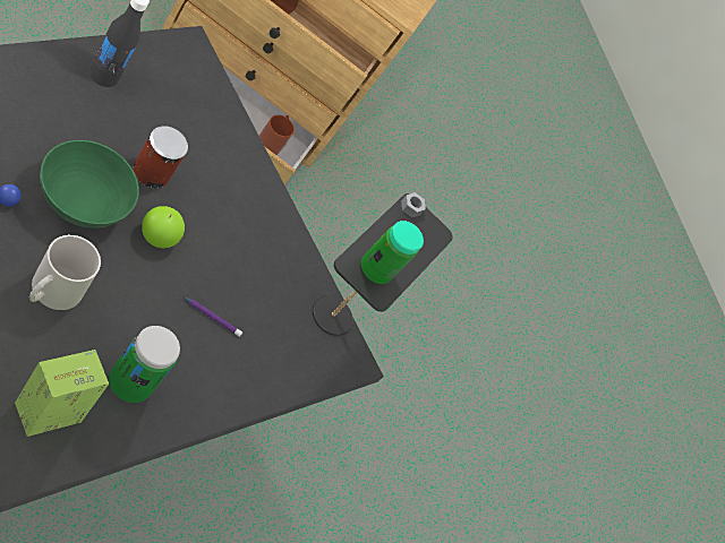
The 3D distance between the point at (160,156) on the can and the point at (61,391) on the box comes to 2 ft.
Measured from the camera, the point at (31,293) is 6 ft away.
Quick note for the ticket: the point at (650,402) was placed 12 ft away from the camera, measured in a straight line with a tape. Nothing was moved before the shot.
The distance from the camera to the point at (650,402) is 12 ft.
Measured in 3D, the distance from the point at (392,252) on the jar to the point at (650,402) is 6 ft.
